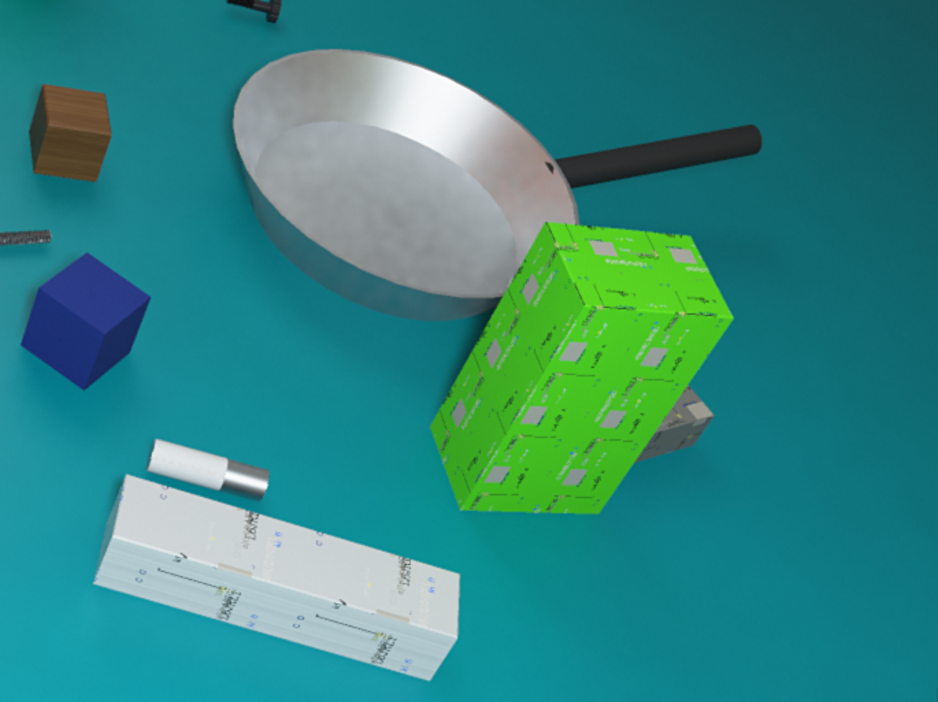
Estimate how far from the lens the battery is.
39.3 inches
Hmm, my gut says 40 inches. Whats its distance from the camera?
39.3 inches
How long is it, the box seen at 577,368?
7.2 inches
